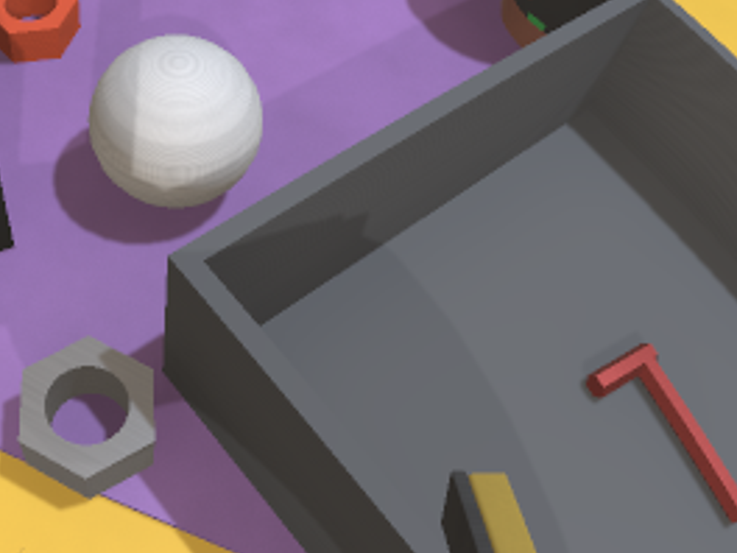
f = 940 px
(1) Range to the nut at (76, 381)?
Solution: around 26.7 centimeters
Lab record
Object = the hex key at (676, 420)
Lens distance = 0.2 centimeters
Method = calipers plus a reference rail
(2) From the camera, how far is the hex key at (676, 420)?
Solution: I think there's been a mix-up: it looks like 30.8 centimeters, not 0.2 centimeters.
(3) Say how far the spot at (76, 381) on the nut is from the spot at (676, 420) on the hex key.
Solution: around 19.8 centimeters
